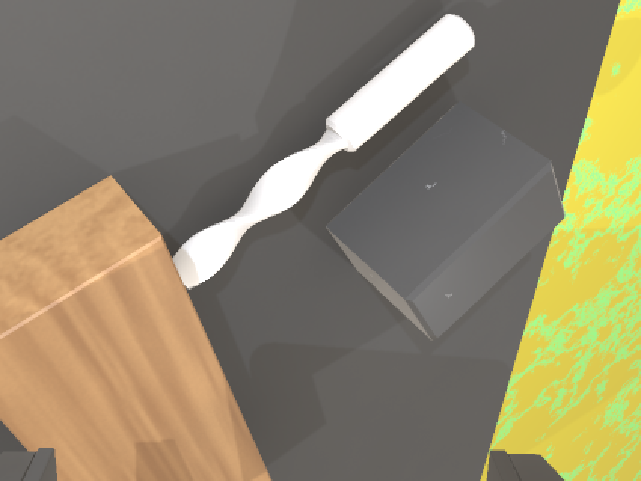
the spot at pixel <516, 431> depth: 87.3 in
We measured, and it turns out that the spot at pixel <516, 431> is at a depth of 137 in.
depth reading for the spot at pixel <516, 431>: 137 in
